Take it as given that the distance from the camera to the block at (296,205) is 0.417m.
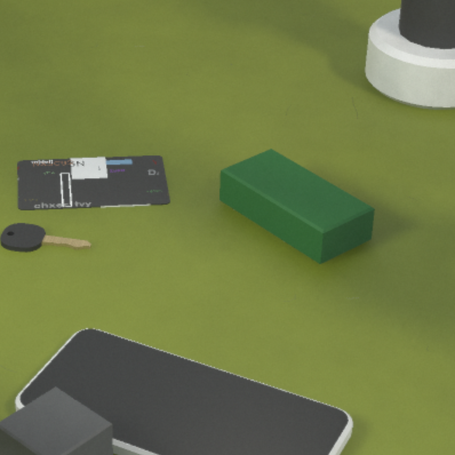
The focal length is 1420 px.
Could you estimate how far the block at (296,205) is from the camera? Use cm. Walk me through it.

Depth ≈ 41.7 cm (from the question)
So the depth is 41.7 cm.
